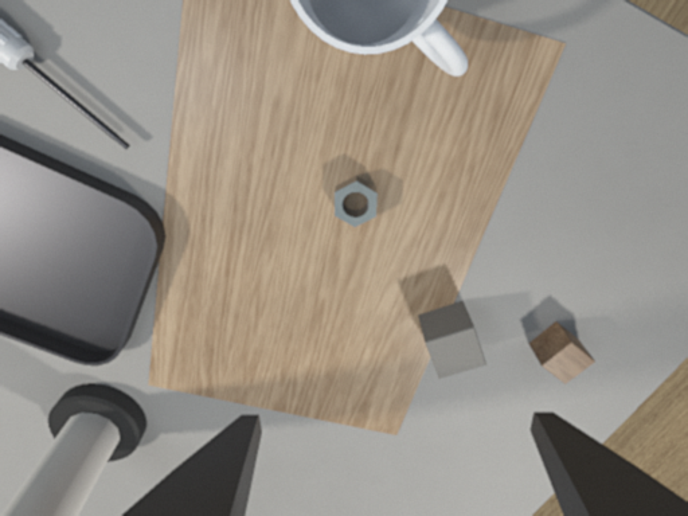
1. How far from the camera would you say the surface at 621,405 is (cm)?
44.9 centimeters.
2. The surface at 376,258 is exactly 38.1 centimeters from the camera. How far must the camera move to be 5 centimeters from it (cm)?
33.1 centimeters.
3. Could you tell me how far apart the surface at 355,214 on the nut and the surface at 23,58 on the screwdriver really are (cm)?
25.1 centimeters.
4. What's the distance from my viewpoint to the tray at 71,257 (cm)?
38.1 centimeters.
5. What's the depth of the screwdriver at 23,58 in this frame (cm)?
30.3 centimeters.
